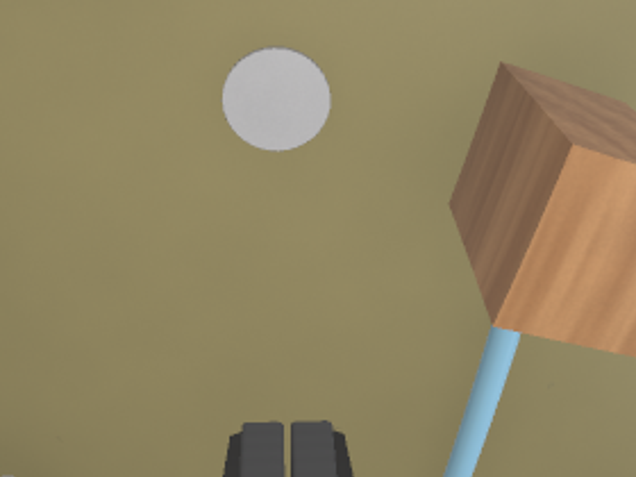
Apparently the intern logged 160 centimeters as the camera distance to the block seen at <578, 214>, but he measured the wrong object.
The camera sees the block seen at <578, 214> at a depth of 11.9 centimeters.
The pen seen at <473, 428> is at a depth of 19.6 centimeters.
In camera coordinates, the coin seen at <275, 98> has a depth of 15.8 centimeters.
